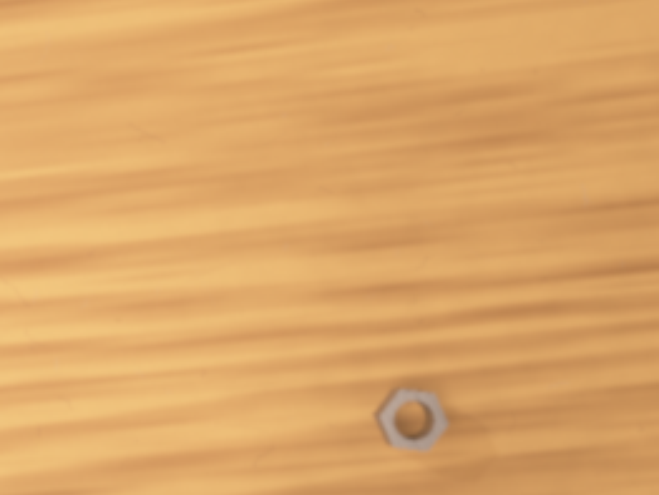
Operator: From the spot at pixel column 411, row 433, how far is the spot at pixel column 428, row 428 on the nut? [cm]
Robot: 0.5
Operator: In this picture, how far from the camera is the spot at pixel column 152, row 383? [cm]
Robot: 15.7
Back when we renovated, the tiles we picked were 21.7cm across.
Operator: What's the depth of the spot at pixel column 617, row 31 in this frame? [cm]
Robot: 18.7
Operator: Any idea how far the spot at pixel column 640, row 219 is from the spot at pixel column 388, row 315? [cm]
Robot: 5.9
